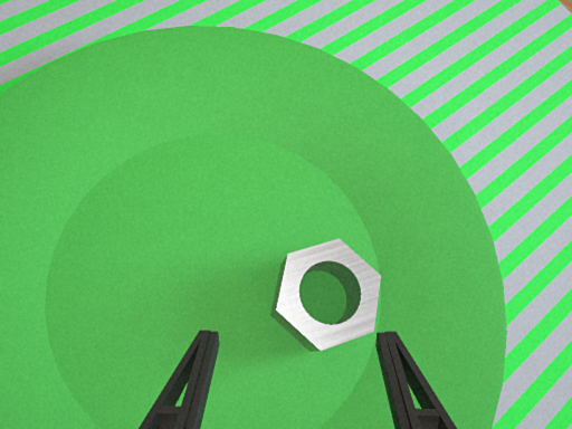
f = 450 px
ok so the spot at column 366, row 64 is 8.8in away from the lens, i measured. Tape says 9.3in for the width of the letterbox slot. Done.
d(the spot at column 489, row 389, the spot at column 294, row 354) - 2.9in
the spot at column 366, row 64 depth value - 8.8in
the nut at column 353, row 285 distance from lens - 6.7in
